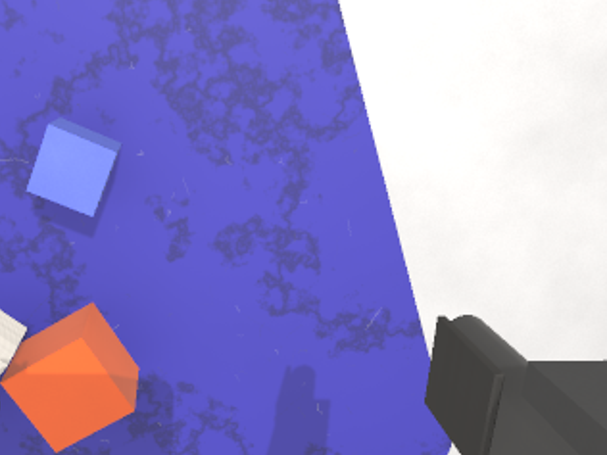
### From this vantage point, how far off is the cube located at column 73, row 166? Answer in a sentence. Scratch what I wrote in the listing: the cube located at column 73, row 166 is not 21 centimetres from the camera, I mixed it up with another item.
It's 20.5 centimetres away.

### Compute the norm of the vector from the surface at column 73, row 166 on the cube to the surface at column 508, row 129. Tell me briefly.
Close to 16.3 centimetres.

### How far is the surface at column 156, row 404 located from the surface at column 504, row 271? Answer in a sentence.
The distance is about 15.6 centimetres.

